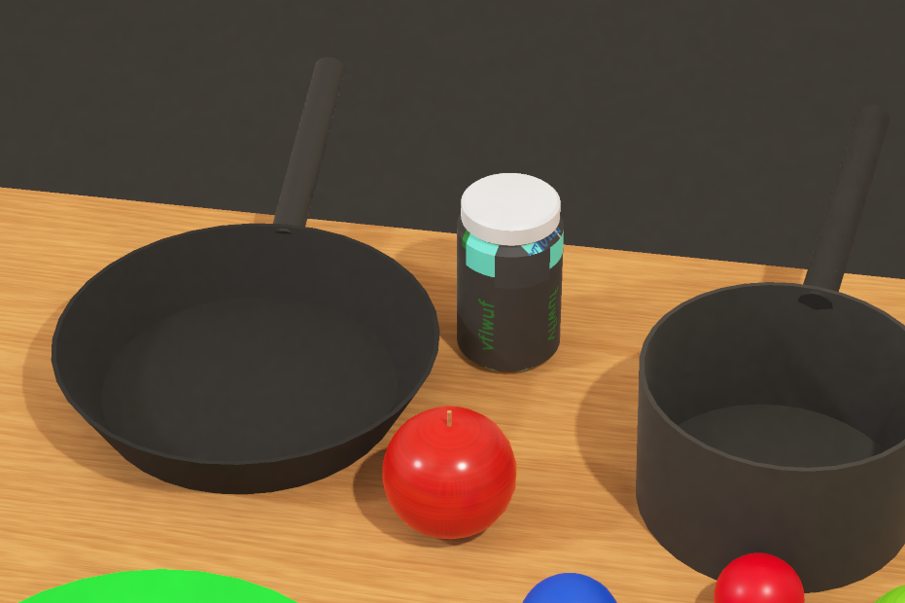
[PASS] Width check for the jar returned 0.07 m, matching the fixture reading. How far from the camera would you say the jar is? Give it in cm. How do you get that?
Actual size = 7.0 cm (given)
Edge pixels: (457, 272), (562, 272)
Size in the image = 562 − 457 = 105 px
Focal length ≈ 2250 px
Depth = focal length × actual size ÷ size in the image = 2250 × 7.0 ÷ 105 = 150.0 cm
